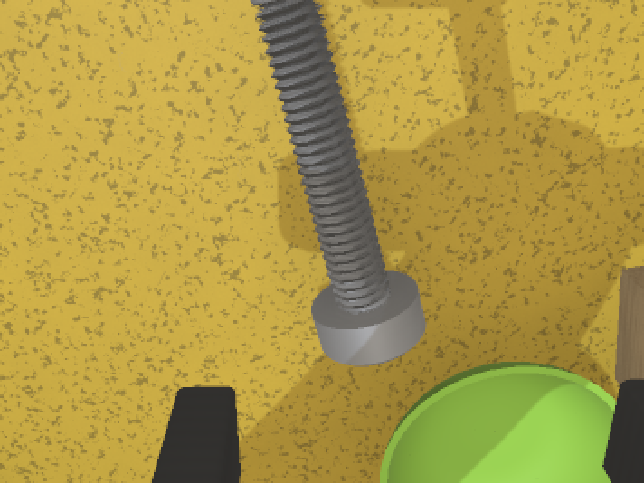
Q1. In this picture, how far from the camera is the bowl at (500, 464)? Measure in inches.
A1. 11 inches

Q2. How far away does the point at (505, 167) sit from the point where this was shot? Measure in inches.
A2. 9 inches

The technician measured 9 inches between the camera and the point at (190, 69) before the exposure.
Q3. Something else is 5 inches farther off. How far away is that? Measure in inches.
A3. 14 inches

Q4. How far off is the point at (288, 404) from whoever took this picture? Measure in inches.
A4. 11 inches

